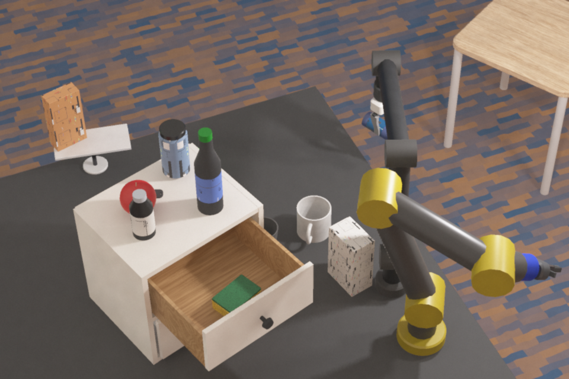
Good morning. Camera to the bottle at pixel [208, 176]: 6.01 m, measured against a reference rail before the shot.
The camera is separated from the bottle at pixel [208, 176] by 6.01 m.
